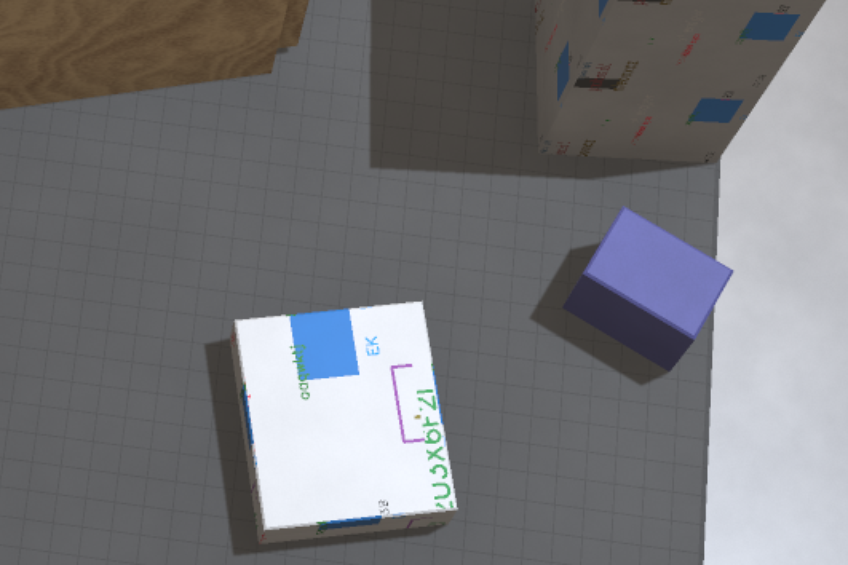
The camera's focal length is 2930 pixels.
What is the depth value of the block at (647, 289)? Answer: 43.5 inches.
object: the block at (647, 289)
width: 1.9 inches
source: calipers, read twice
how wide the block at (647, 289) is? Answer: 1.9 inches.
